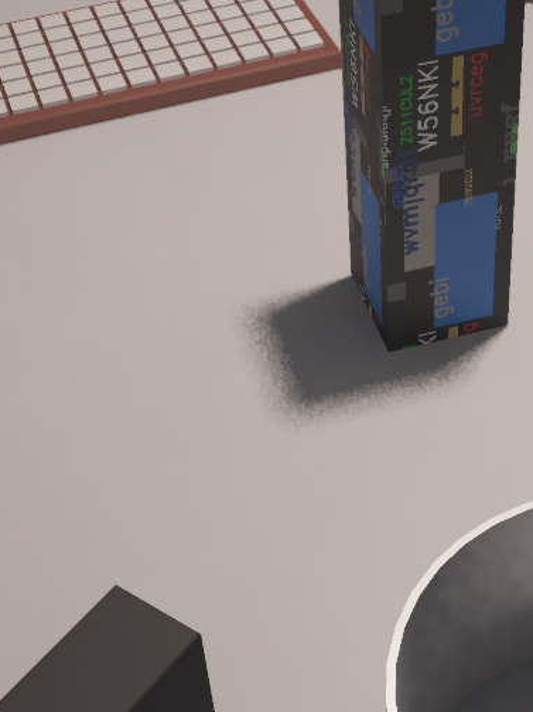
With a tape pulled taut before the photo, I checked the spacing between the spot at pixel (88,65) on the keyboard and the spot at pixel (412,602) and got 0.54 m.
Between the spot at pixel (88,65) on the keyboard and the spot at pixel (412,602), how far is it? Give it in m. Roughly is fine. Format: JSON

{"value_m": 0.54}

